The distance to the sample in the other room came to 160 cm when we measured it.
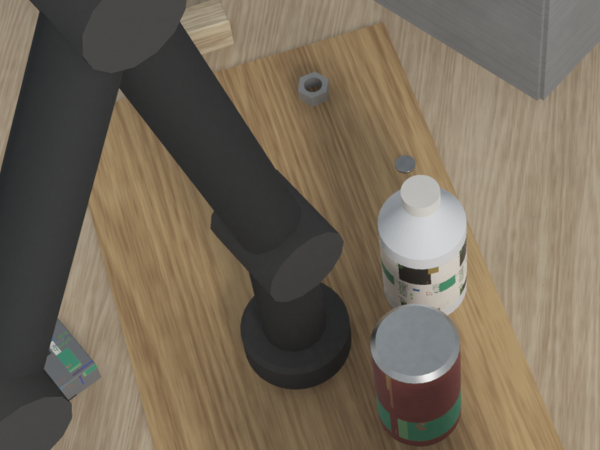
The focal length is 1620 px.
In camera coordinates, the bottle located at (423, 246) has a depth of 125 cm.
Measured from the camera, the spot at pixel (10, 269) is 90 cm away.
